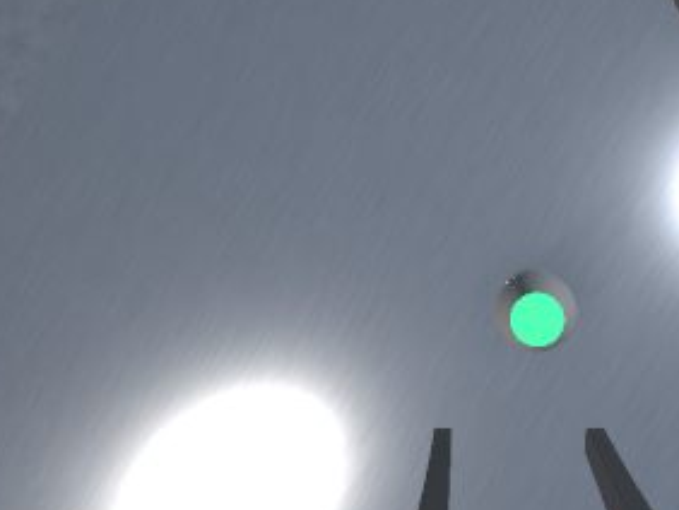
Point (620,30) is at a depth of 42.3 centimetres.
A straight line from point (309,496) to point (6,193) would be 40.5 centimetres long.
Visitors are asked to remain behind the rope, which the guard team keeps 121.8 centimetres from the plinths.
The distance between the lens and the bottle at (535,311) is 29.3 centimetres.
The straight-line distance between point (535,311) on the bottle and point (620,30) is 28.9 centimetres.
